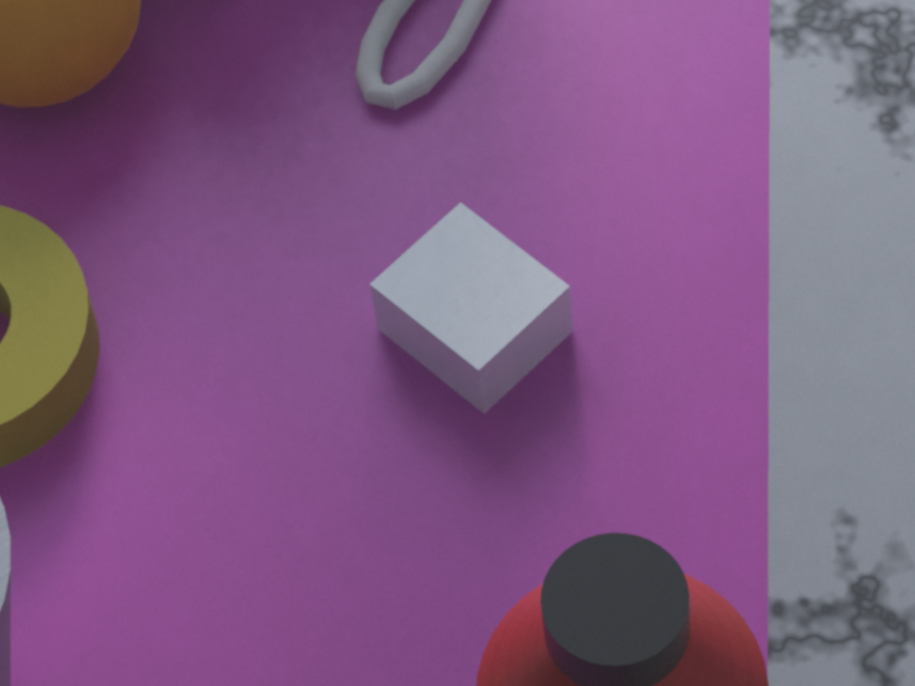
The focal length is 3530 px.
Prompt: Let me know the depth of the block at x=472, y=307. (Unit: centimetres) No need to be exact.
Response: 89

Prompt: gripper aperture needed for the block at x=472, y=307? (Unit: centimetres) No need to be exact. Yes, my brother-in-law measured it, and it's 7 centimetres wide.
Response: 7

